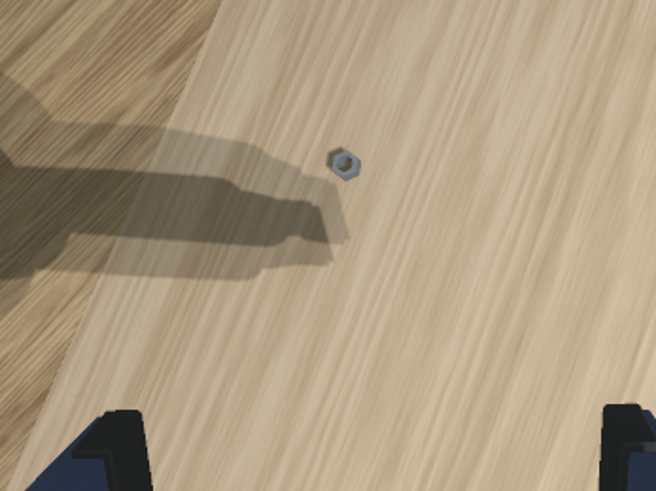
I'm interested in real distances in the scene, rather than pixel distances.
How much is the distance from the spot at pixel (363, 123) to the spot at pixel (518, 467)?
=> About 14.3 centimetres.
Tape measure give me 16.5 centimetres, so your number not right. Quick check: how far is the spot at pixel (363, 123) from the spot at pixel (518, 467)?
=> 16.5 centimetres.
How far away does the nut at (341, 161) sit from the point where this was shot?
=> About 34.5 centimetres.
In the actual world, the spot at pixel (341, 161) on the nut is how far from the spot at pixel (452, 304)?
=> About 8.4 centimetres.
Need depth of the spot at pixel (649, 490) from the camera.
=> About 12.6 centimetres.
